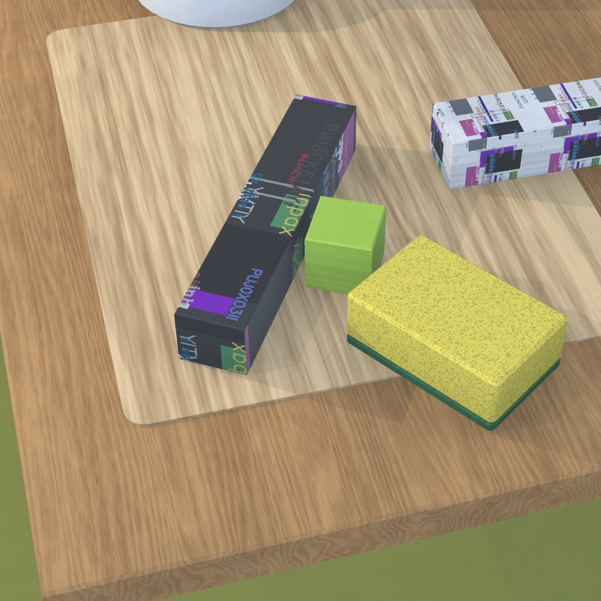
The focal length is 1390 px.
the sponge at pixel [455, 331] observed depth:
74cm
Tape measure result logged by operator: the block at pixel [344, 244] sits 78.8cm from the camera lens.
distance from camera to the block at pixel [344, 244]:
78.8cm
